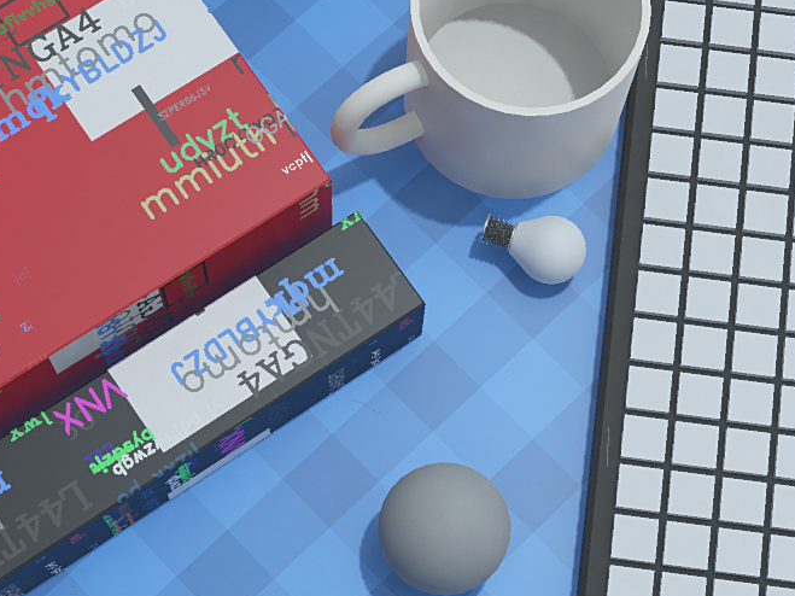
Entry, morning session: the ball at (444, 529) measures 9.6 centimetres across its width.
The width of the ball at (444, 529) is 9.6 centimetres.
